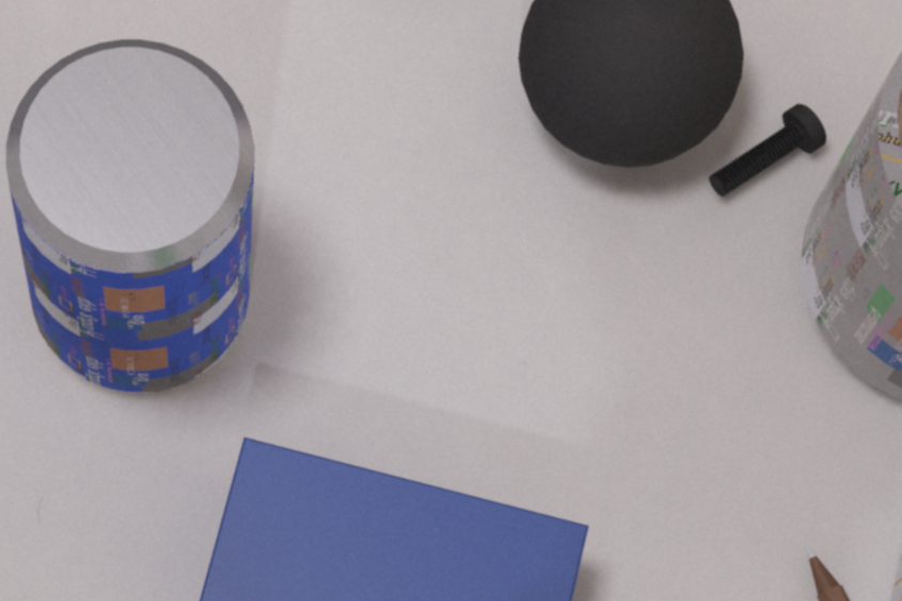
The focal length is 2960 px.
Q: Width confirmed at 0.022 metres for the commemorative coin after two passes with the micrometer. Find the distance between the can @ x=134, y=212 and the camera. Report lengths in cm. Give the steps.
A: Physical size ≈ 6.4 cm
Edge pixels: (15, 216), (252, 216)
Size in pixels = 252 - 15 = 237 px
Distance = focal length * physical size / size in pixels = 2960 * 6.4 / 237 = 79.9 cm
